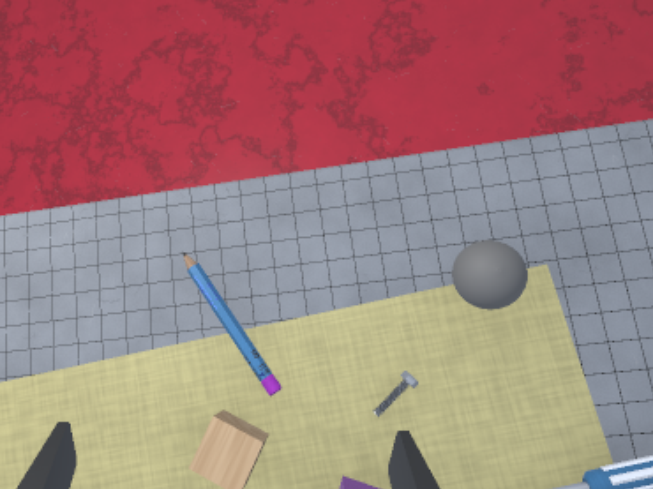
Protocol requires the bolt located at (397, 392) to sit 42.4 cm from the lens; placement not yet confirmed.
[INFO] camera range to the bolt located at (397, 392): 33.2 cm
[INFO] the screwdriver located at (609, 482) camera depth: 31.7 cm
